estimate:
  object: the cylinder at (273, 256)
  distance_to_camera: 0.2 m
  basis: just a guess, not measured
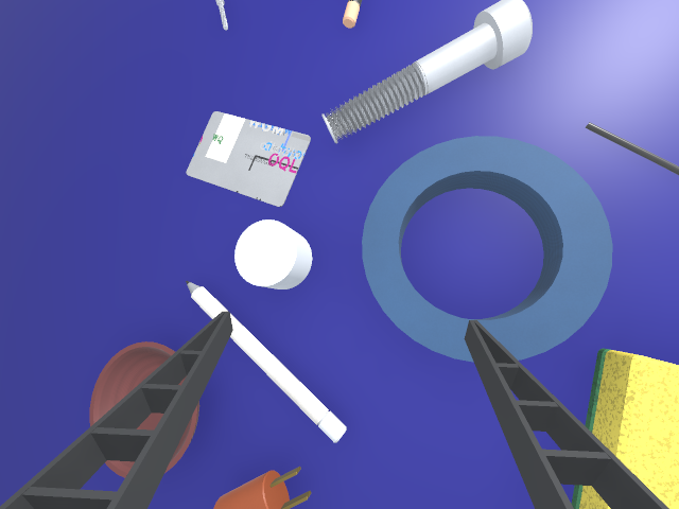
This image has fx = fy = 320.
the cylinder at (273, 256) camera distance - 0.18 m
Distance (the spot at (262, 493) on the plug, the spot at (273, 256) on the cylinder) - 0.124 m
